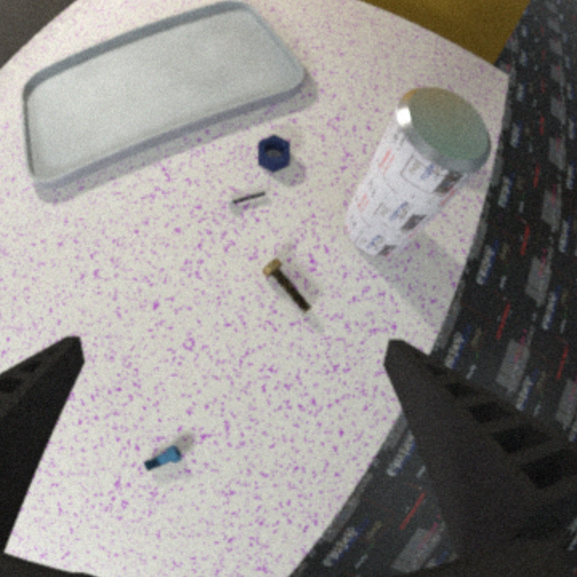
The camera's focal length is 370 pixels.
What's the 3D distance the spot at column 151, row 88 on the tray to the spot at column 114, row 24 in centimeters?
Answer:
Roughly 14.3cm.
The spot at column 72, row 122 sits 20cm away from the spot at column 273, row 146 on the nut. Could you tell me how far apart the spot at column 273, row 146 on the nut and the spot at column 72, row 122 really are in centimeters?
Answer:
I get 20cm.
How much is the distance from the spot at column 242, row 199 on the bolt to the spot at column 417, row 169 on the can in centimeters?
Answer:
It comes to 15.3cm.
